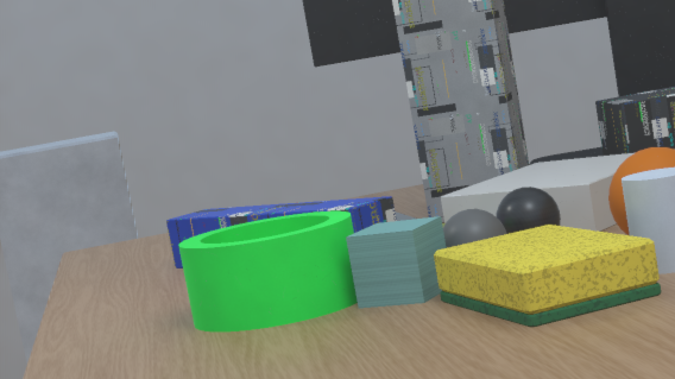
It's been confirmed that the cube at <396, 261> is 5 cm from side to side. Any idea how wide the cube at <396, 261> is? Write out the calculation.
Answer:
Actual size ≈ 5.0 cm (from the question)
So the width is 5.0 cm.
